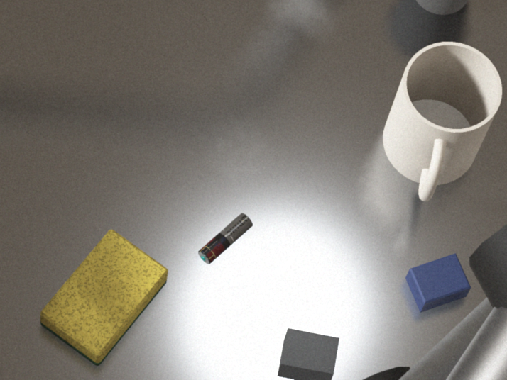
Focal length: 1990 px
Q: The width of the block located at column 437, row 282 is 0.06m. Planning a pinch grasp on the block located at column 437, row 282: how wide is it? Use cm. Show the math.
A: Actual size ≈ 6.0 cm (as stated)
Answer: 6.0 cm
